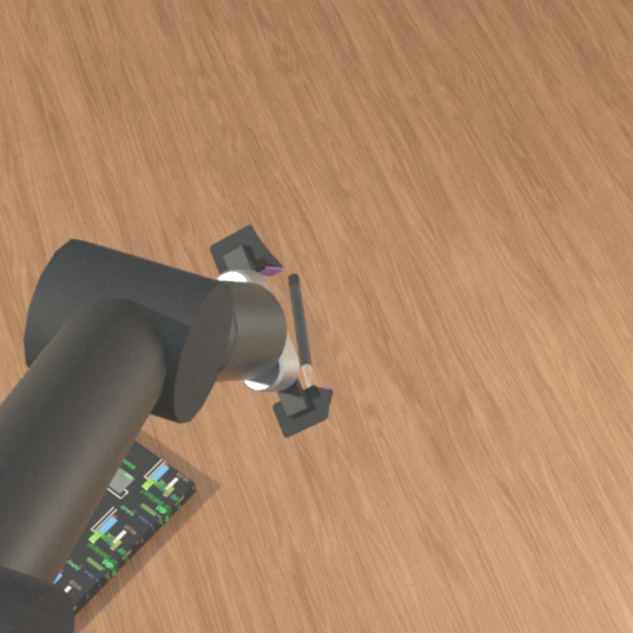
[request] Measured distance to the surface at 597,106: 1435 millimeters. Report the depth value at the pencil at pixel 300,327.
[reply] The camera is 918 millimeters from the pencil at pixel 300,327.
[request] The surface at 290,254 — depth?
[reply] It's 1311 millimeters away.
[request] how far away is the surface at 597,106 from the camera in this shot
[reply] 1435 millimeters from the camera.
